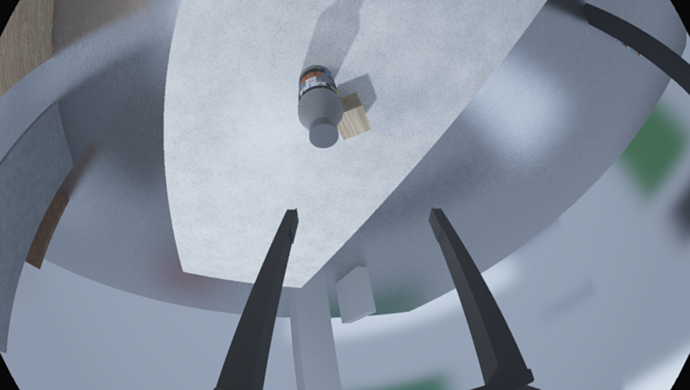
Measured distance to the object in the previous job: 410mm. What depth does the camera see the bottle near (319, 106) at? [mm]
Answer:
234mm
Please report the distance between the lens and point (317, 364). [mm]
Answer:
1550mm
